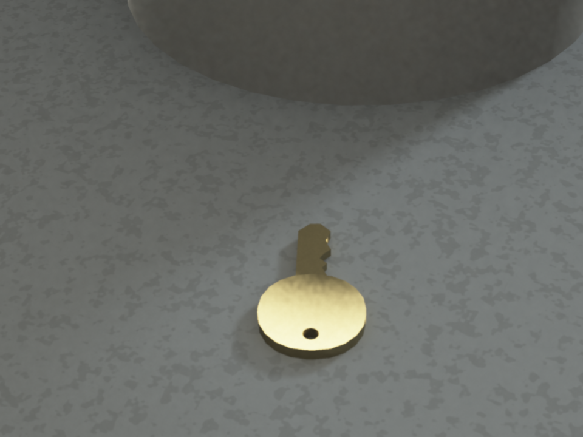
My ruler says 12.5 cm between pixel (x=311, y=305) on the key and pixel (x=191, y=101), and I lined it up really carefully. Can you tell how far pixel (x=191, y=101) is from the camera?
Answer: About 45.6 cm.
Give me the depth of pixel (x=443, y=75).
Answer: About 44.6 cm.
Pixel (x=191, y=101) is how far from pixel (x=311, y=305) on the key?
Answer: 12.5 cm.
